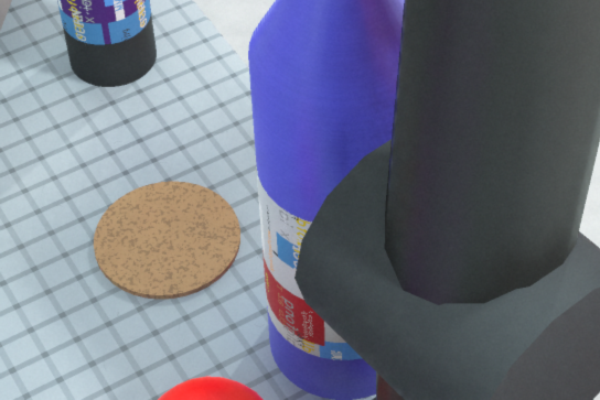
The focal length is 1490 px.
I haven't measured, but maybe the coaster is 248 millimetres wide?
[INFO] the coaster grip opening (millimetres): 90
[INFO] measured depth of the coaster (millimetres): 915
